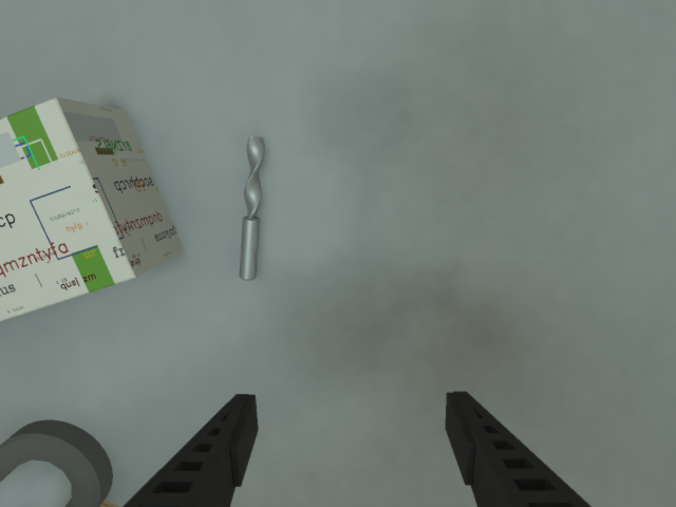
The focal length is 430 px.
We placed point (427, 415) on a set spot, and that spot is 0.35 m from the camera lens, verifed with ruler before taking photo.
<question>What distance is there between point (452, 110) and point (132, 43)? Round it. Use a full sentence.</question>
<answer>The segment joining point (452, 110) and point (132, 43) has a length of 0.23 m.</answer>
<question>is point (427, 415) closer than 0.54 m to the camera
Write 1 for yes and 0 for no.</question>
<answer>1</answer>
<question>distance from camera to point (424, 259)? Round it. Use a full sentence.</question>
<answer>The z-distance from the camera to point (424, 259) is 0.32 m.</answer>
